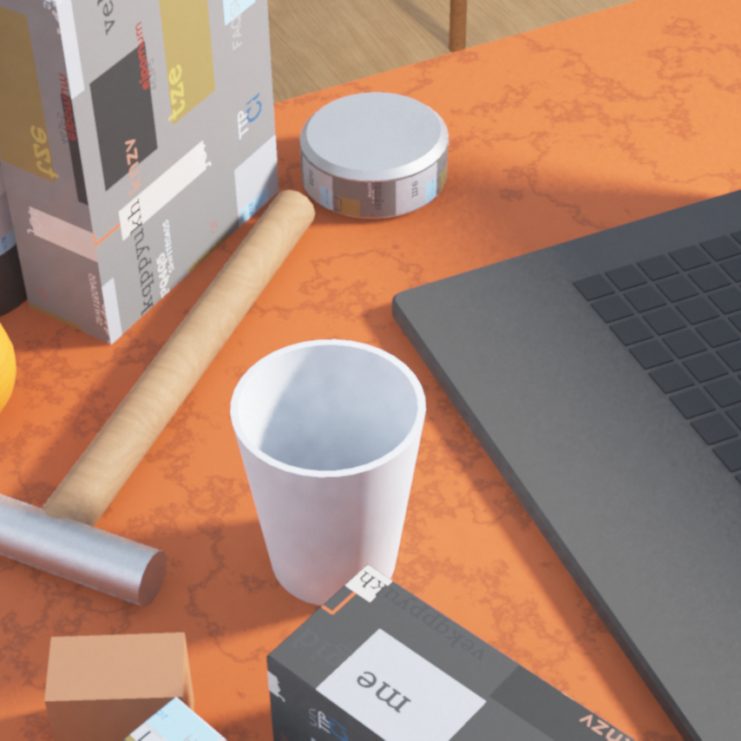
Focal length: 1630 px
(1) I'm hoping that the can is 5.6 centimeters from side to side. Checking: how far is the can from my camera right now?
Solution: Around 92.1 centimeters.
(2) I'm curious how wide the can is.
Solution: Around 8.3 centimeters.
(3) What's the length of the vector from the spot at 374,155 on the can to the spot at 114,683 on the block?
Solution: Around 38.5 centimeters.
